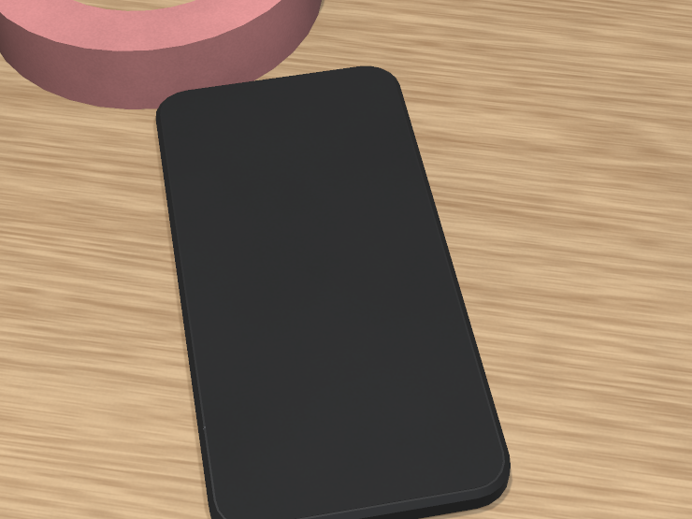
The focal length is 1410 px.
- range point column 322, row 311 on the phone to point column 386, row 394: 3.1 cm.
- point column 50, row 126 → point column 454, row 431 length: 16.5 cm.
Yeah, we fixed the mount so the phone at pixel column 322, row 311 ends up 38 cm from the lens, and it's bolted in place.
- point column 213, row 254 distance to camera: 39.3 cm.
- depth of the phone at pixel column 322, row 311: 38 cm.
